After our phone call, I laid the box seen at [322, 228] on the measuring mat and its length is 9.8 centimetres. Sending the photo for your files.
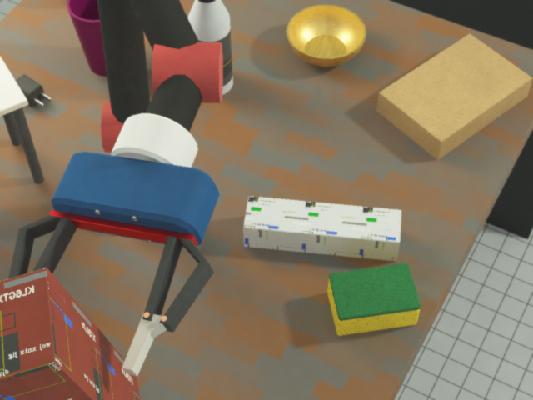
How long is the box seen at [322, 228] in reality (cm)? 9.8 cm.
